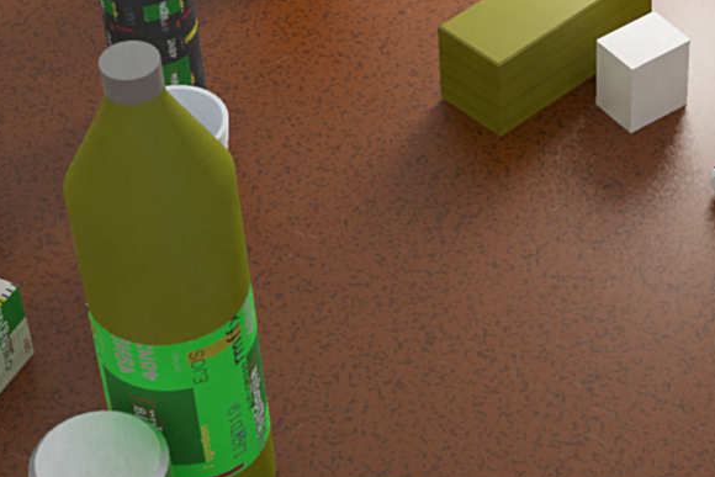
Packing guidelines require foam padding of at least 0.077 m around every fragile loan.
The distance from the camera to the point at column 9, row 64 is 1.678 m.
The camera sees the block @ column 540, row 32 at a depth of 1.57 m.
